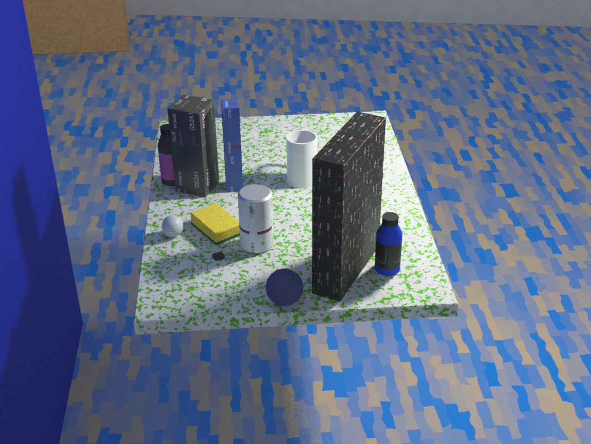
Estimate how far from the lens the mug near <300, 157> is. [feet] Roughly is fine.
~6 ft.
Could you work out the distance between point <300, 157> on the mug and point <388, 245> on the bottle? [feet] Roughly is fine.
~1 ft.
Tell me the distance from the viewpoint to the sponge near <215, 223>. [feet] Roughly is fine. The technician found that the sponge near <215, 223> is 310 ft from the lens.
About 6 ft, going by the photo. Is 310 ft a typo?
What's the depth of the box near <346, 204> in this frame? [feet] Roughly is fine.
~5 ft.
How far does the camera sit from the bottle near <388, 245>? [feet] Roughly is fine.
~5 ft.
